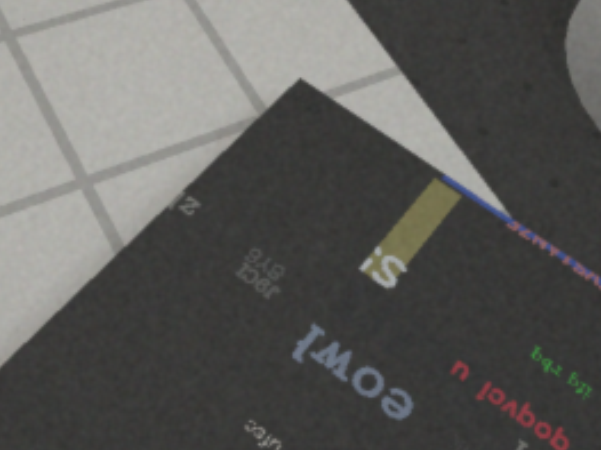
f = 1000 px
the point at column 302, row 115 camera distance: 22.6 cm
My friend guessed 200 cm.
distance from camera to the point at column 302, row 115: 22.6 cm
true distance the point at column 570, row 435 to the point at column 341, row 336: 4.7 cm
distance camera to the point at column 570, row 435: 19.6 cm
